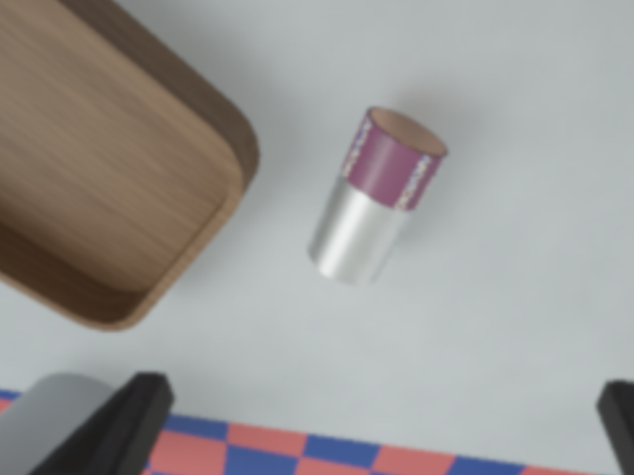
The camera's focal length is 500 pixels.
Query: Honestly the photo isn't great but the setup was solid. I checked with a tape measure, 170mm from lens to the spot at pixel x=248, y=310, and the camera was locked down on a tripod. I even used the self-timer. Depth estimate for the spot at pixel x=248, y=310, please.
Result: 170mm
